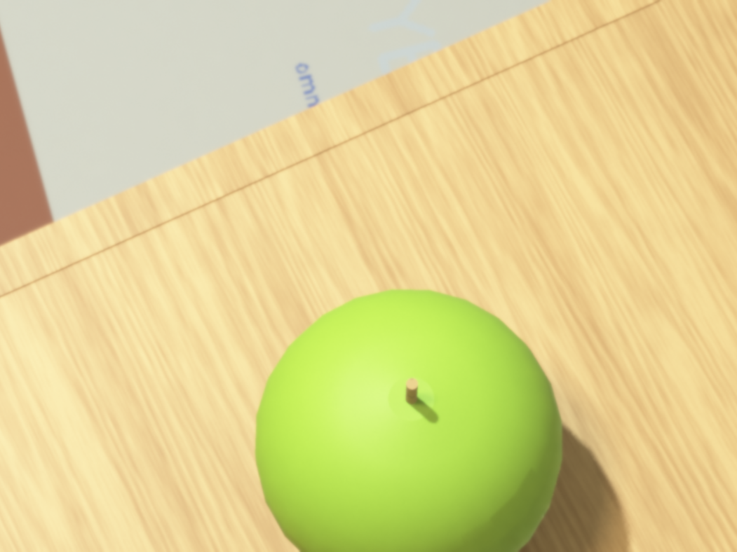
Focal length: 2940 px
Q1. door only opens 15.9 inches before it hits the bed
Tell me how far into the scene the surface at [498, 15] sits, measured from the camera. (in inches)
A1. 48.9 inches.

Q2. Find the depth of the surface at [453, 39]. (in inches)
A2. 48.7 inches.

